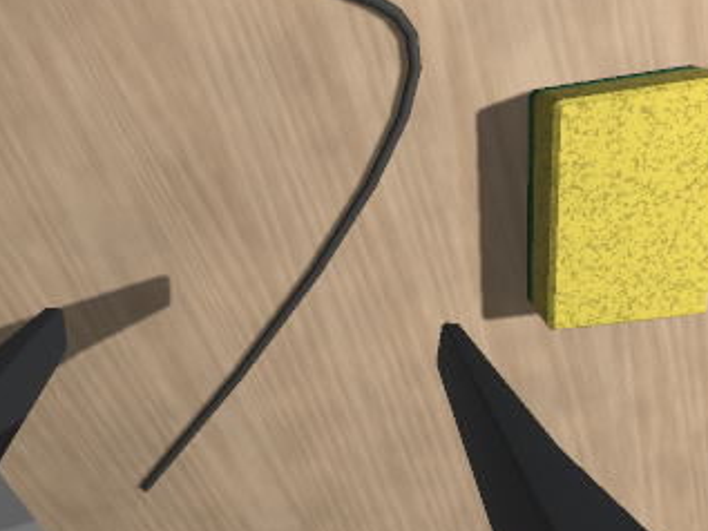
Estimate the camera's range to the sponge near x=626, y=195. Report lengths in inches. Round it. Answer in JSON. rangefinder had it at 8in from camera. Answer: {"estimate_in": 8}
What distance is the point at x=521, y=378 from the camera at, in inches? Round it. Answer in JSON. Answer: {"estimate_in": 10}
